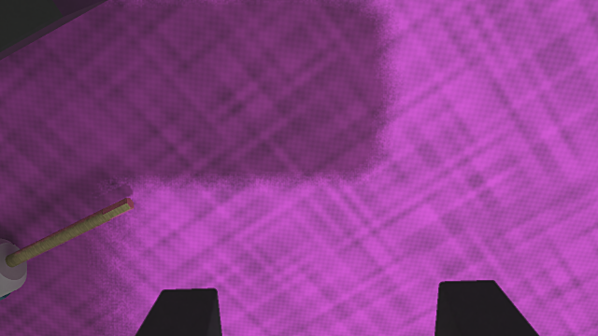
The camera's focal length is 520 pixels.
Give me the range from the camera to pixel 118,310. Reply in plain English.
Roughly 21.2 cm.
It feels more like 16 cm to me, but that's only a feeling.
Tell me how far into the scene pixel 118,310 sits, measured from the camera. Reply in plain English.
The camera is 21.2 cm from pixel 118,310.
